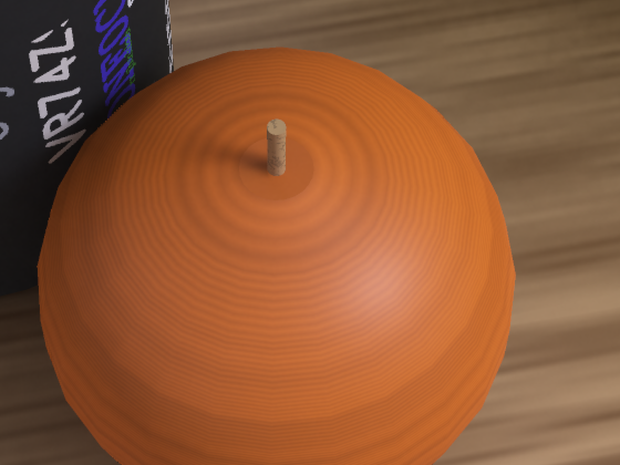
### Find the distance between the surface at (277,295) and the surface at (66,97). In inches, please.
1.9

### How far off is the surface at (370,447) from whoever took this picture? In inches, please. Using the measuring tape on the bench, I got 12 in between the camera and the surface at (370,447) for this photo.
12

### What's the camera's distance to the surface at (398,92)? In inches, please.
12.6

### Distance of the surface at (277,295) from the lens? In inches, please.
11.6

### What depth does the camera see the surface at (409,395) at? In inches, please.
11.9

